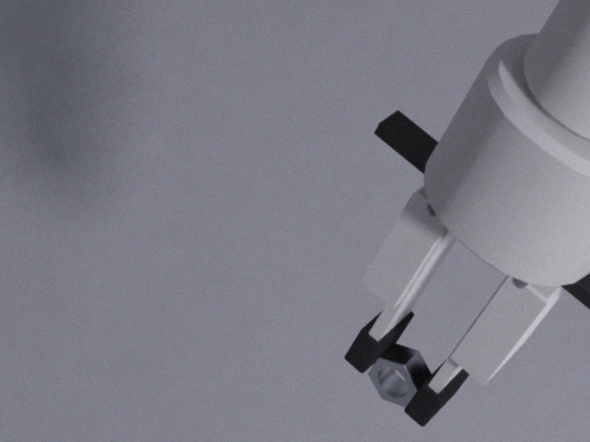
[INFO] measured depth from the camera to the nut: 0.44 m.
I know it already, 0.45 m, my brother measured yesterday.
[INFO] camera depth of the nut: 0.45 m.
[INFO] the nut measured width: 0.02 m.
